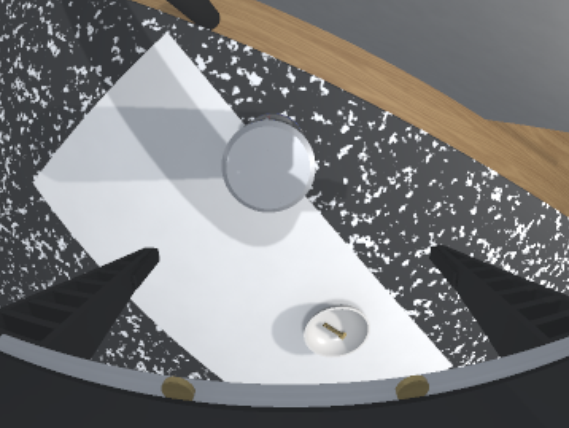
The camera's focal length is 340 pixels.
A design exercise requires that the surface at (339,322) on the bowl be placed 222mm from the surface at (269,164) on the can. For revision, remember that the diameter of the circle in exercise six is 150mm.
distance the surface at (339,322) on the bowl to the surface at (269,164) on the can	263mm
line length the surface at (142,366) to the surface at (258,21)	1122mm
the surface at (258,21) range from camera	1092mm
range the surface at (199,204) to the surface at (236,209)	41mm
